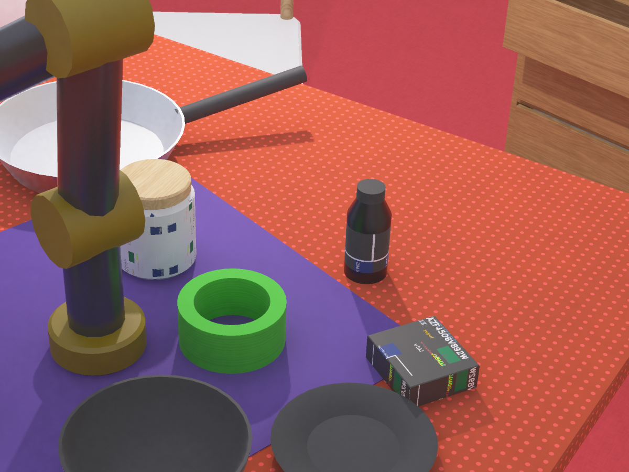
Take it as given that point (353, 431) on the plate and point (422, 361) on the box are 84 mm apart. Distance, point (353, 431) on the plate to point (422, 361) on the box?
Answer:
It comes to 84 mm.
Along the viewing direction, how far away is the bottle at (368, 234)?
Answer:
1098 mm from the camera.
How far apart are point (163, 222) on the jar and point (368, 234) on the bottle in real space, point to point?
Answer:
177 mm
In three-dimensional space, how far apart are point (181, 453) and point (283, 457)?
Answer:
It comes to 76 mm.
